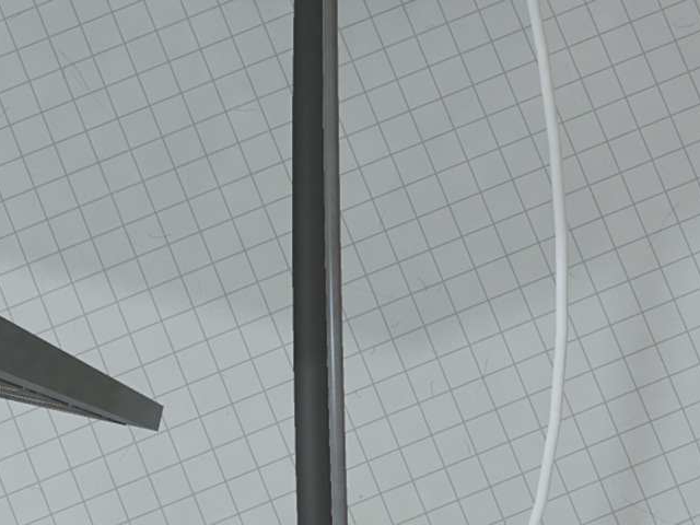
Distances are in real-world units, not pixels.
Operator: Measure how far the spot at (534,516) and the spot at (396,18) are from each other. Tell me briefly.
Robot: roughly 26.8 centimeters
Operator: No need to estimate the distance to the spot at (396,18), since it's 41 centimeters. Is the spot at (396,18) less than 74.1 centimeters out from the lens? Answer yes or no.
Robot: Yes.
